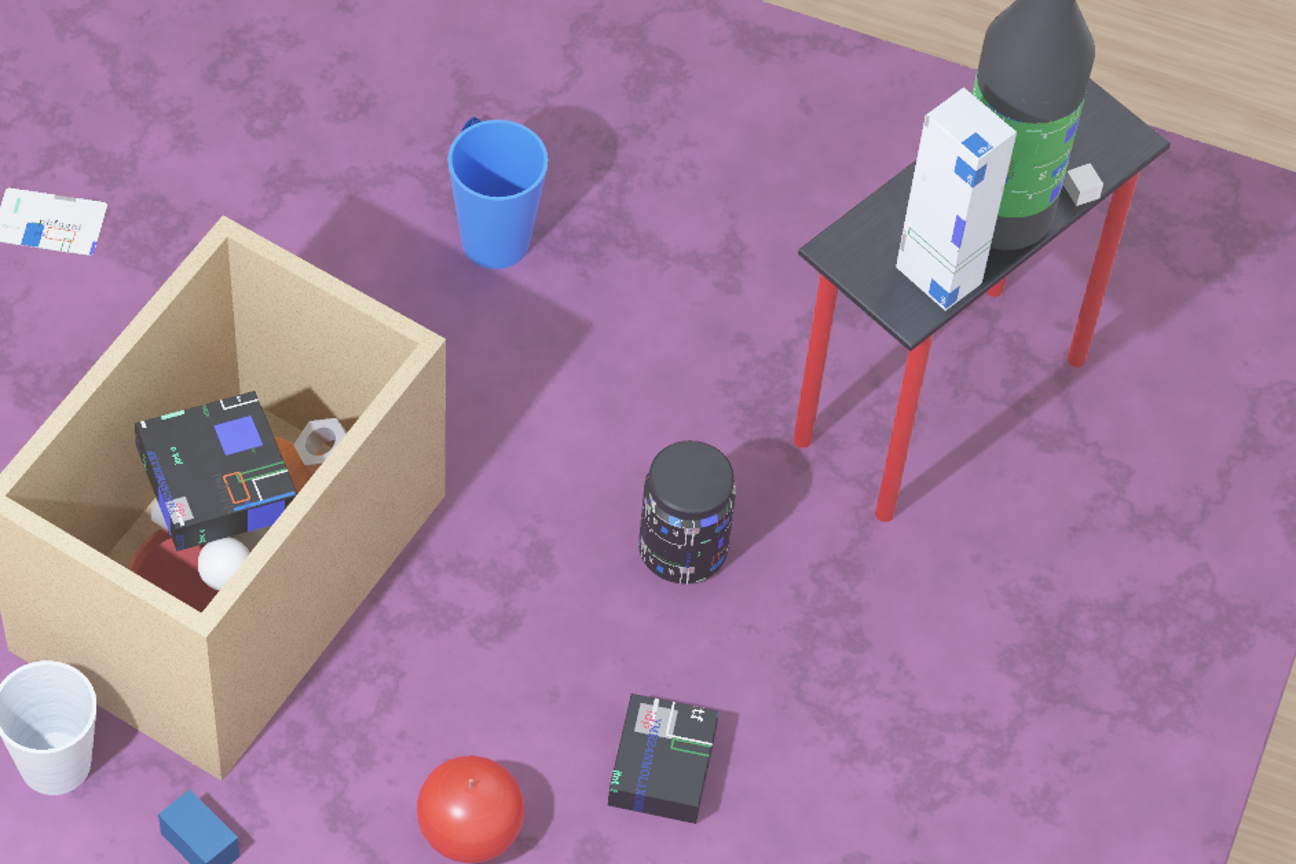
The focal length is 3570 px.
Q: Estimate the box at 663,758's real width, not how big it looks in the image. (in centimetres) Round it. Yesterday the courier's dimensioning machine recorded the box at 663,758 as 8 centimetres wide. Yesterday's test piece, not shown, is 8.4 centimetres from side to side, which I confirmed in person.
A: 8 centimetres
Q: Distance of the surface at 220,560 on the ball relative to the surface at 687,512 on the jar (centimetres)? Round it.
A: 41 centimetres
